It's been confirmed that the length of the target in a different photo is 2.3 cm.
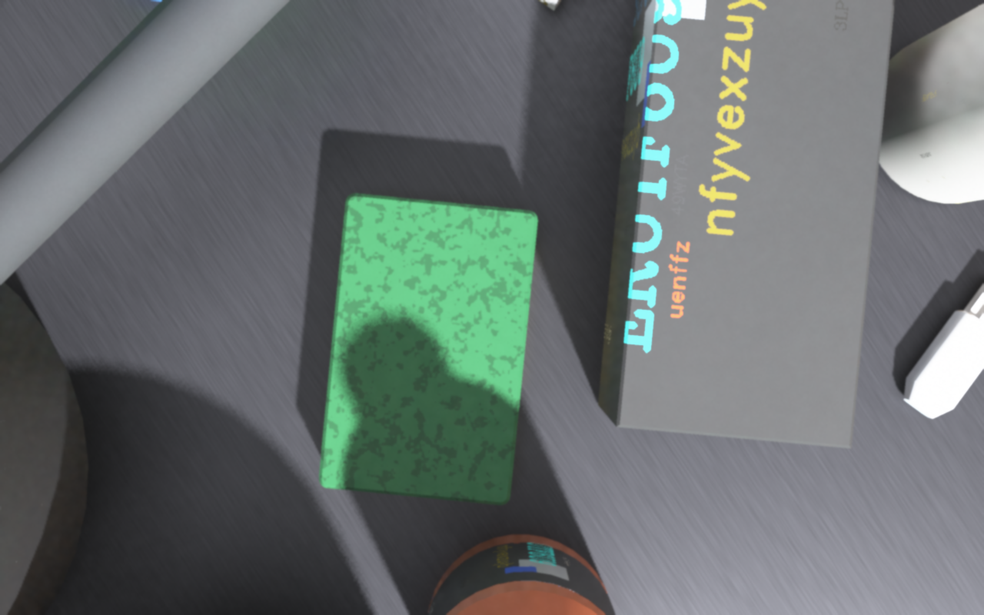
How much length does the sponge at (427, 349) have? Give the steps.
Distance from the camera ≈ 45.9 cm
Endpoints: (413, 496), (442, 202)
Apparent size = √((442 − 413)² + (496 − 202)²) = 295 px
Focal length ≈ 1530 px
True size = distance from the camera × apparent size ÷ focal length = 45.9 × 295 ÷ 1530 = 8.8 cm
